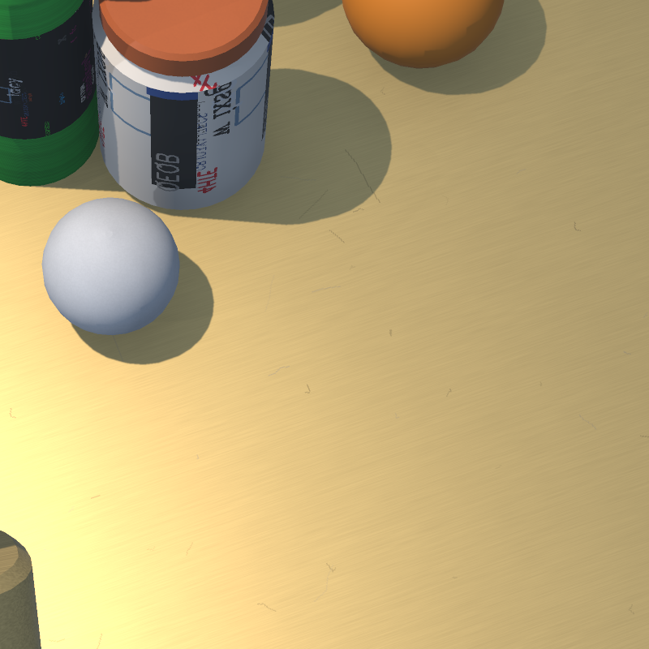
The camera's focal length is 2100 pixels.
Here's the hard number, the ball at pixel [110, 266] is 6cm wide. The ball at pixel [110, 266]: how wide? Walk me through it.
Real span ≈ 6.0 cm (given)
No estimate is needed, so the answer is 6.0 cm.
